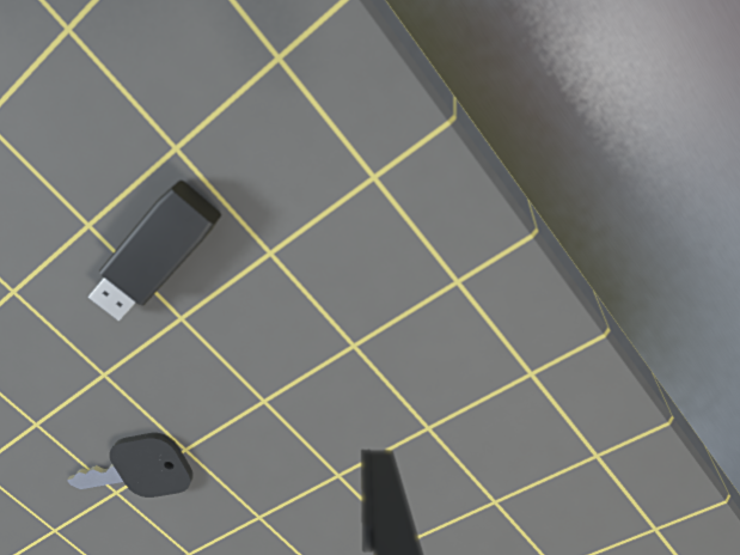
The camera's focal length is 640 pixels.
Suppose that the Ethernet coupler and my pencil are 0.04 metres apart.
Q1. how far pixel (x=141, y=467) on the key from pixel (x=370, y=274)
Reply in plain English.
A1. Pixel (x=141, y=467) on the key and pixel (x=370, y=274) are 0.12 metres apart.

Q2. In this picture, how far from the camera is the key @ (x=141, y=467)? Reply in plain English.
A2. The depth at the key @ (x=141, y=467) is 0.24 metres.

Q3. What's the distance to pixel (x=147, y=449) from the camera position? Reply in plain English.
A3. The depth at pixel (x=147, y=449) is 0.24 metres.

